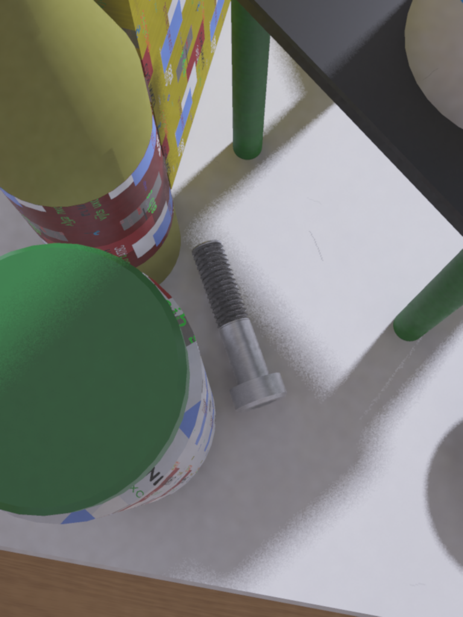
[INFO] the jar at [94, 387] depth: 0.17 meters
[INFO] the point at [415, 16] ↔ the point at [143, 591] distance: 0.974 meters
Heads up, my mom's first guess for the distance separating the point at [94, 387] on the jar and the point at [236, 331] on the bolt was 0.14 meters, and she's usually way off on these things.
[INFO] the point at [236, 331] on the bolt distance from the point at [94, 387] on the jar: 0.137 meters
